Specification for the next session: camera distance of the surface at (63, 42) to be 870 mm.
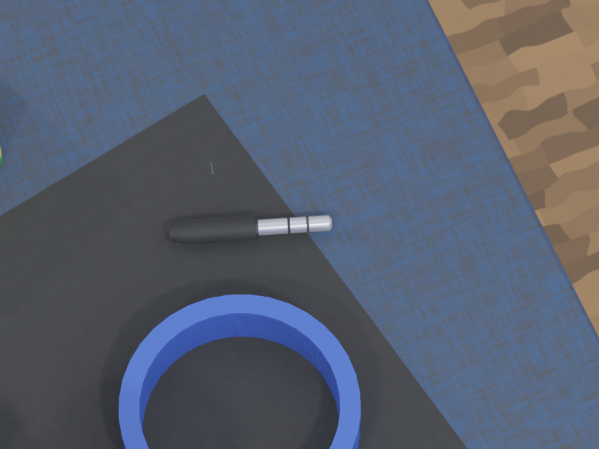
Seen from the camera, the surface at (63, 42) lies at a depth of 1143 mm.
